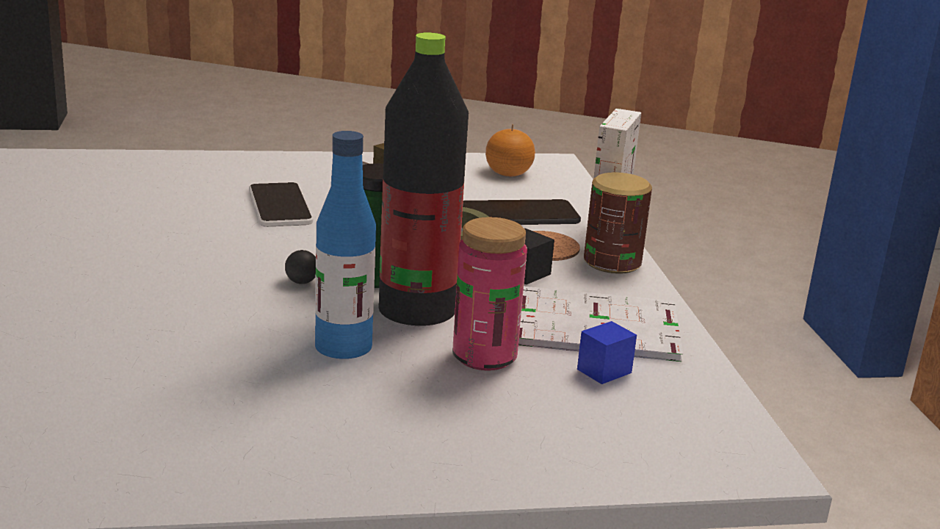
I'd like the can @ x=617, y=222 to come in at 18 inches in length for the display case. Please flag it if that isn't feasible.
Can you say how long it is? Approximately 4.9 inches
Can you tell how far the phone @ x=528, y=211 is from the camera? Approximately 61.9 inches
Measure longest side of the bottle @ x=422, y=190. Approximately 12.4 inches
